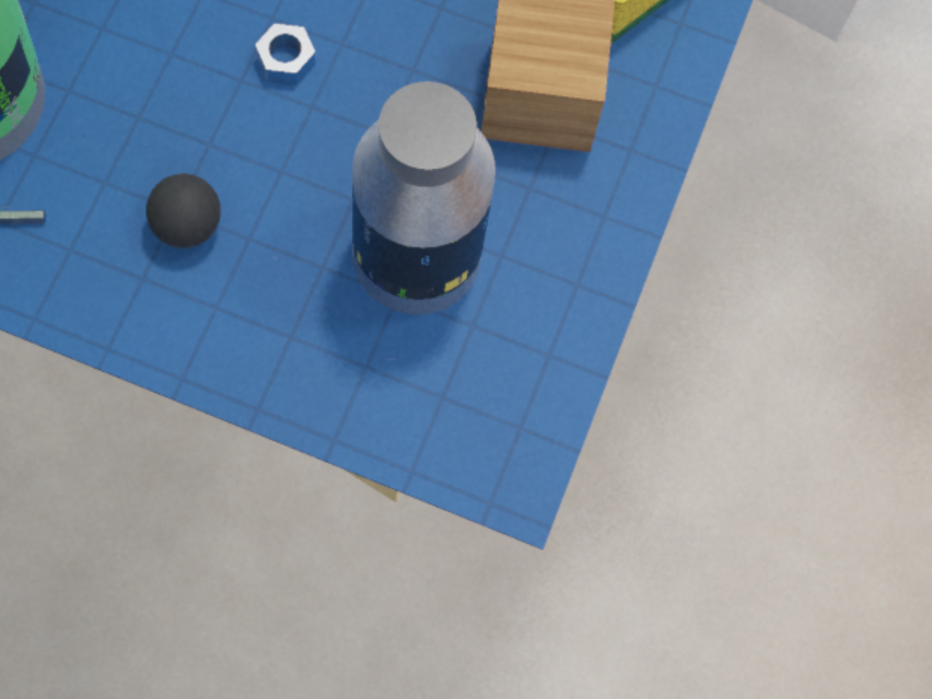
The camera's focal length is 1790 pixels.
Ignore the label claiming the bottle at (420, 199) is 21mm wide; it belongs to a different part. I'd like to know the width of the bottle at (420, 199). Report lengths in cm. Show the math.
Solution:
Distance from the camera ≈ 57.4 cm
Endpoints: (353, 198), (491, 198)
Size in pixels = 491 − 353 = 138 px
Actual size = distance from the camera × size in pixels ÷ focal length = 57.4 × 138 ÷ 1790 = 4.4 cm
